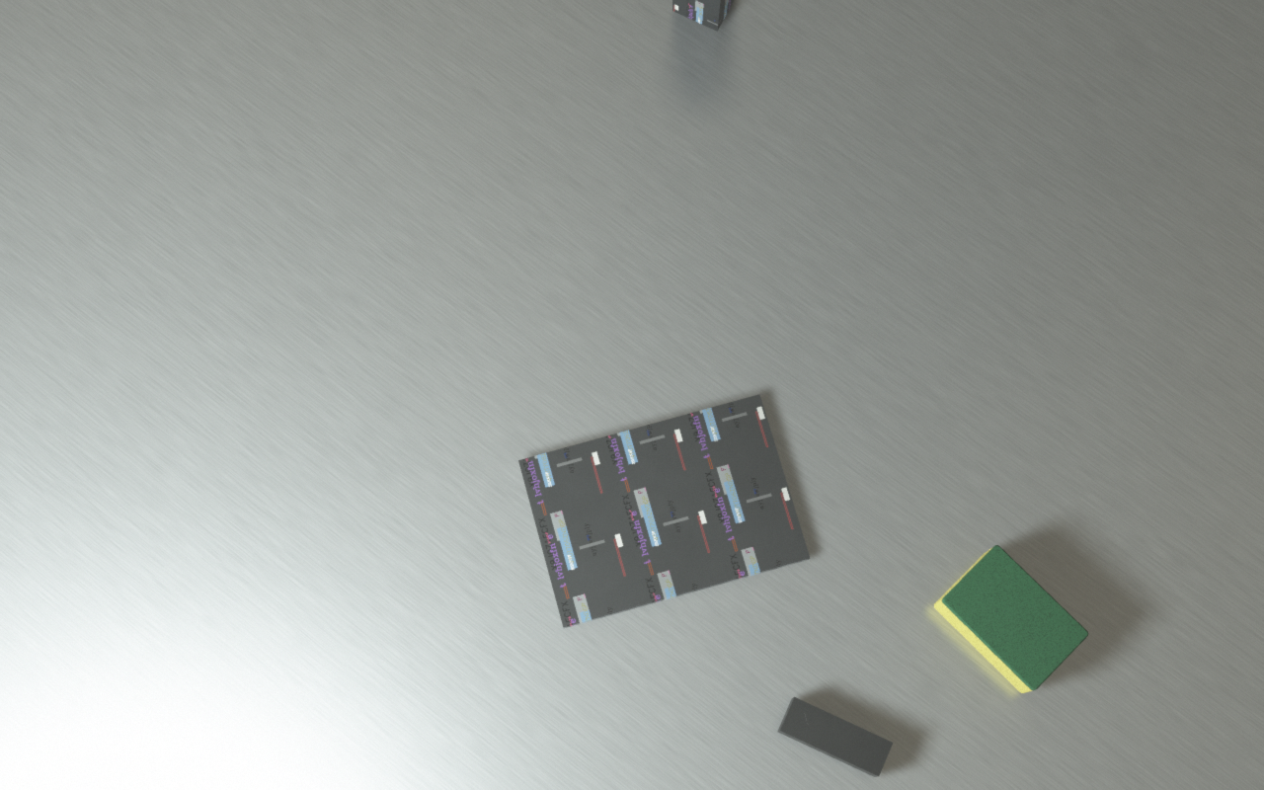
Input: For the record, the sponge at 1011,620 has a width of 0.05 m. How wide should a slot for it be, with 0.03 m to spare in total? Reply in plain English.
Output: That comes to 0.08 m.
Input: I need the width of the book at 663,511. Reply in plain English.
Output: 0.1 m
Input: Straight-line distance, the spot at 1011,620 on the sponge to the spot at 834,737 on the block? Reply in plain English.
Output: It comes to 0.12 m.
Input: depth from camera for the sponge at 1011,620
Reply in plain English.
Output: That's 0.91 m.
